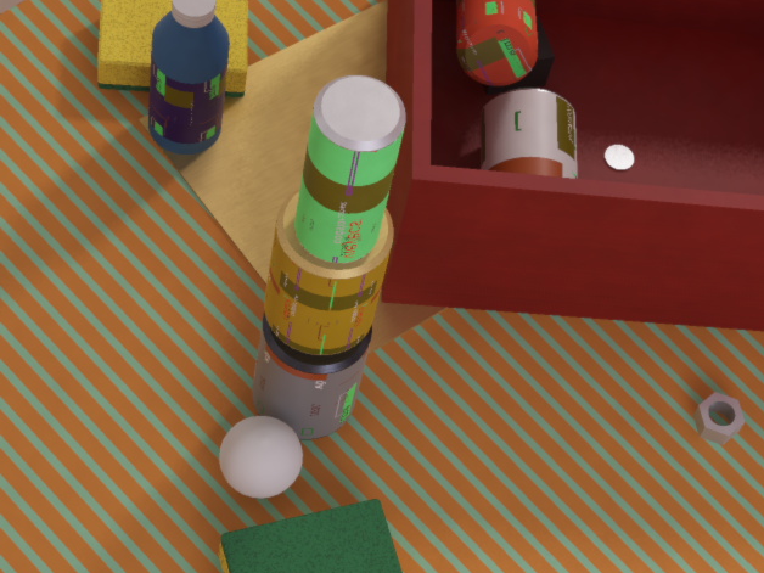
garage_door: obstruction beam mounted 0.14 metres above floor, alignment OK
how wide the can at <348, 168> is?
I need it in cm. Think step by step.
Depth ≈ 116.8 cm
Edge pixels: (304, 162), (392, 176)
Size in pixels = sqrt((392 - 304)^2 + (176 - 162)^2) = 89 px
Focal length ≈ 1990 px
Real size = depth * size in pixels / focal length = 116.8 * 89 / 1990 = 5.2 cm
